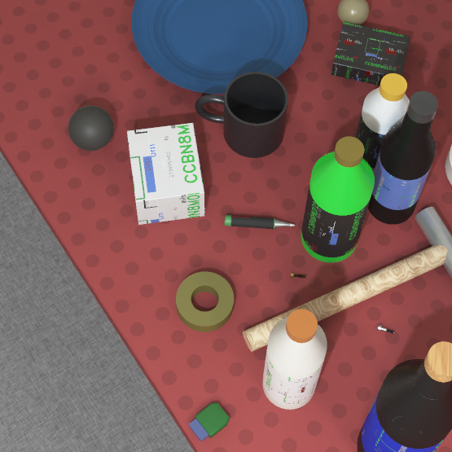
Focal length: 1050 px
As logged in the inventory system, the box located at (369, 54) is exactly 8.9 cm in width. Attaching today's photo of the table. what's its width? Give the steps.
Real span ≈ 8.9 cm, as given
Answer: 8.9 cm
